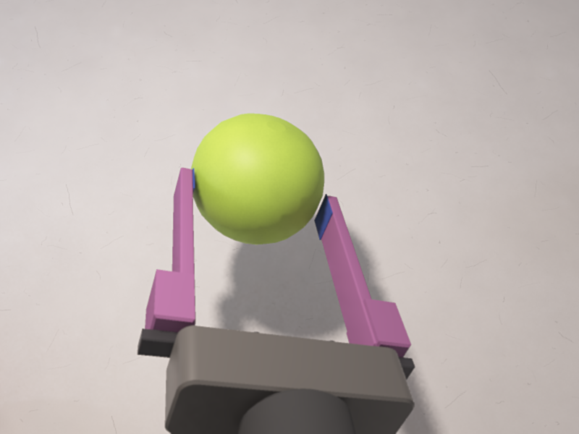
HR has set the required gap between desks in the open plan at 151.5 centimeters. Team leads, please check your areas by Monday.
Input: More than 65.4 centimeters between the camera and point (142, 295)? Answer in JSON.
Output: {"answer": false}
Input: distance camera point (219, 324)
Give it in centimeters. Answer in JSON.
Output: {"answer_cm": 44.1}
